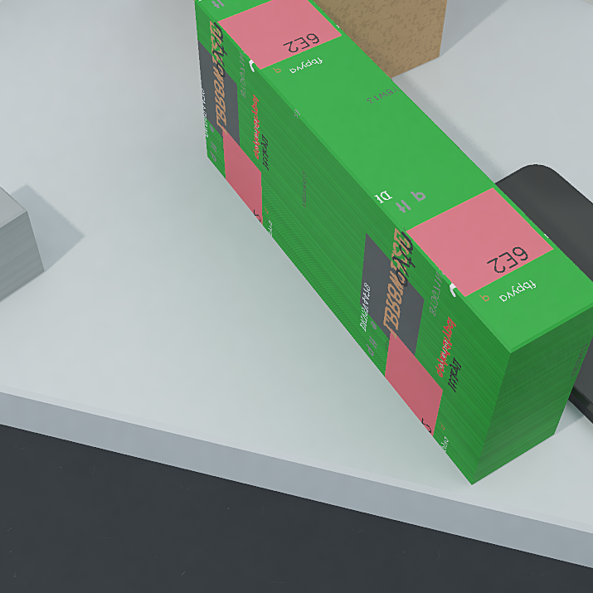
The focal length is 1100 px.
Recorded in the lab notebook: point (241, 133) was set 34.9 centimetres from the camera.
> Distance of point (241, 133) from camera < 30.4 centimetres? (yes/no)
No
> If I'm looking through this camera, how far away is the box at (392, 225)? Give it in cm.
Around 28.3 centimetres
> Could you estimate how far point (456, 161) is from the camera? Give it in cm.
Around 29.4 centimetres
